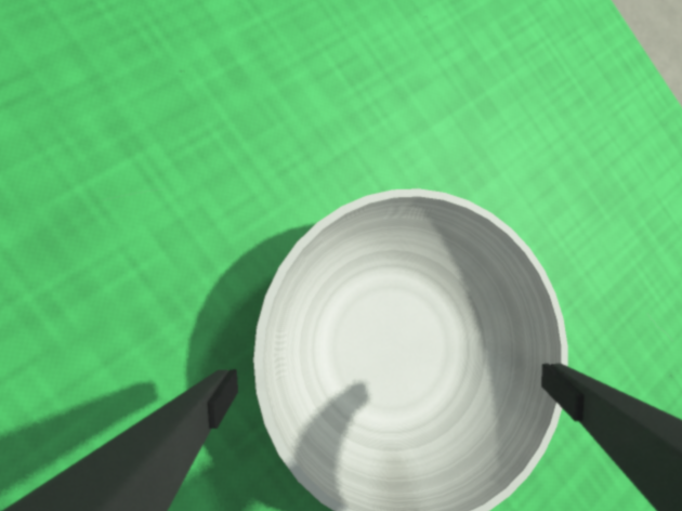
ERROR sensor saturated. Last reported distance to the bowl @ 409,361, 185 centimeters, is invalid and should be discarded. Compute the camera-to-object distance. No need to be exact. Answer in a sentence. In camera coordinates, the bowl @ 409,361 has a depth of 20 centimeters.
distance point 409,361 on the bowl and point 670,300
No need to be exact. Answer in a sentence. The Euclidean distance from point 409,361 on the bowl to point 670,300 measures 16 centimeters.
